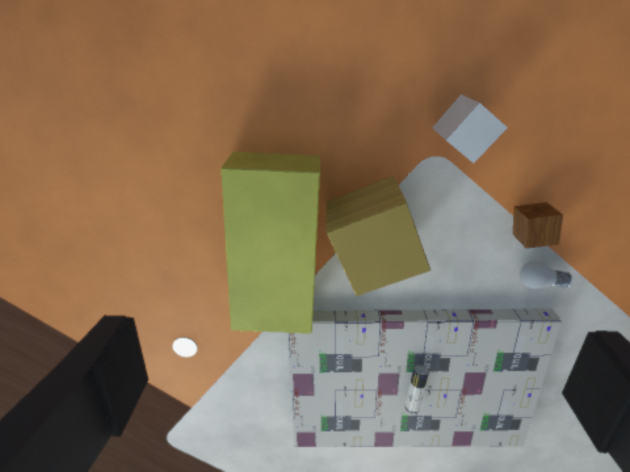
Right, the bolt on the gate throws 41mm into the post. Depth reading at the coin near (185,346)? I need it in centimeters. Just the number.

40.1

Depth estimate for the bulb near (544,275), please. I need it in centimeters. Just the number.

33.5

